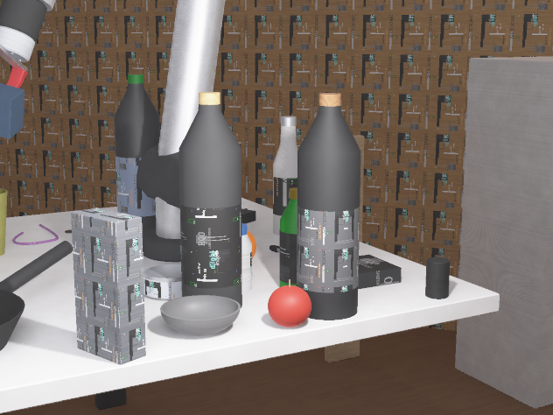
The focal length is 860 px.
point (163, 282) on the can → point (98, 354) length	9 inches
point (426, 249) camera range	146.8 inches
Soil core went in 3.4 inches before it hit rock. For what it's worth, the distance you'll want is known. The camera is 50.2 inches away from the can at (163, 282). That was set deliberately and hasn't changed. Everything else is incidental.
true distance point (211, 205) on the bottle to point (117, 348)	9.8 inches
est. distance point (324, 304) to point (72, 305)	14.6 inches
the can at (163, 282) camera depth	50.2 inches
